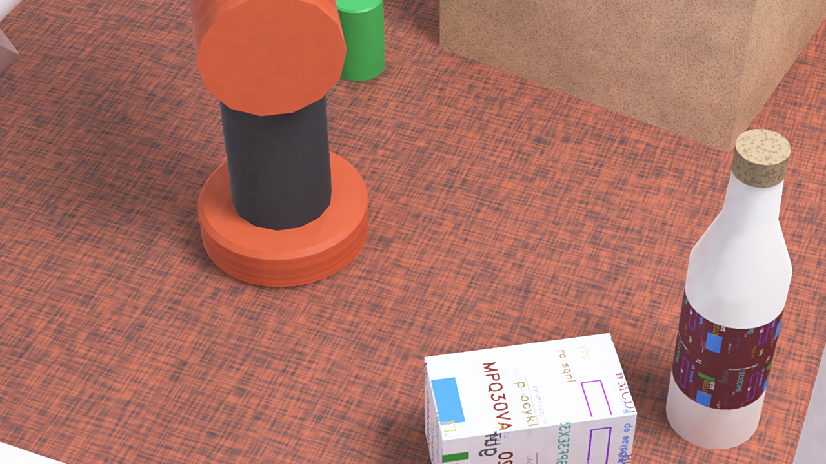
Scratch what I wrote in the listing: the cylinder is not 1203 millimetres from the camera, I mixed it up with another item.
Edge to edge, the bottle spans 59 millimetres.
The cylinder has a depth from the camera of 1235 millimetres.
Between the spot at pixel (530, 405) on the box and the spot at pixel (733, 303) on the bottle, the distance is 134 millimetres.
